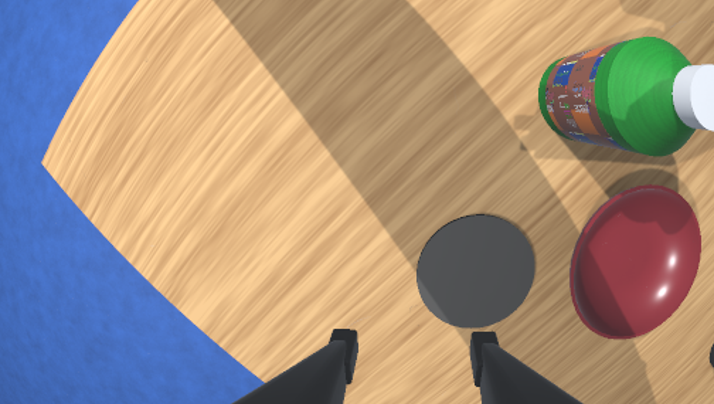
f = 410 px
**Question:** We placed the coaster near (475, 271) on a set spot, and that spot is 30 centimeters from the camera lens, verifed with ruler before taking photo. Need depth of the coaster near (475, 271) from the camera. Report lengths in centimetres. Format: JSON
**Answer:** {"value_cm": 30}

